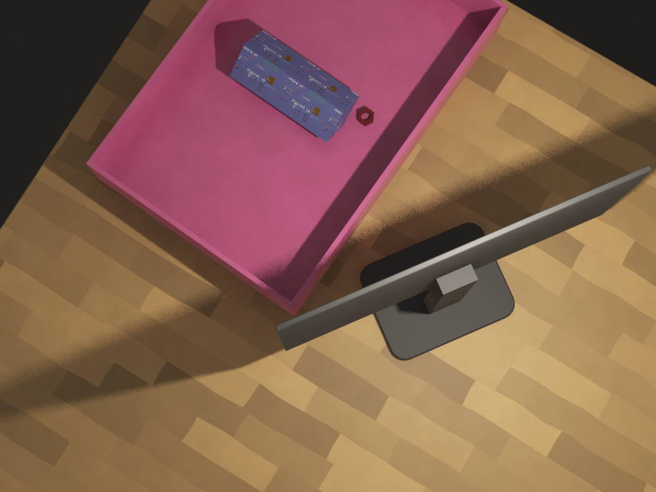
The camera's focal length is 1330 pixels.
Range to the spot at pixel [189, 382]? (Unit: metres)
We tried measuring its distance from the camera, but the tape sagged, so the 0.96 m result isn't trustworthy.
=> about 2.17 m
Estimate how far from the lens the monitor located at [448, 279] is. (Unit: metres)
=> about 1.91 m
